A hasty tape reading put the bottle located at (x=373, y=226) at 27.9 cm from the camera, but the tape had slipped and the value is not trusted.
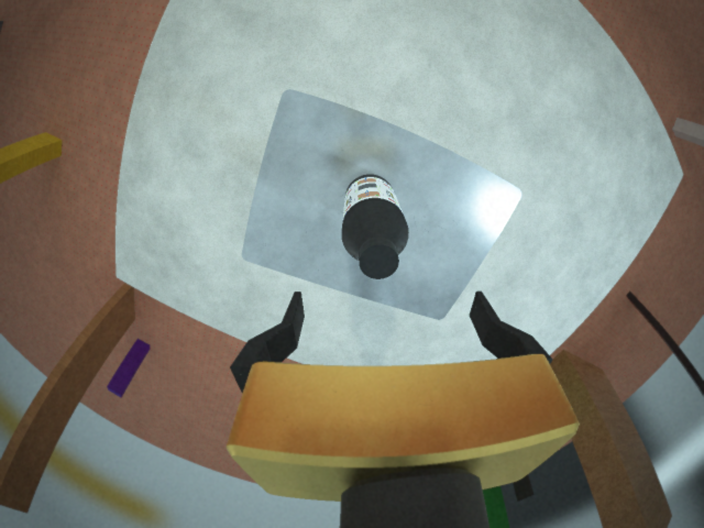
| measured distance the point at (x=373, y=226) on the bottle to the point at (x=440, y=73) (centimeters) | 20.5 |
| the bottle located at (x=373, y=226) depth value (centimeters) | 22.4 |
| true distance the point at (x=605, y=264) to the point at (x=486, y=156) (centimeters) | 34.6 |
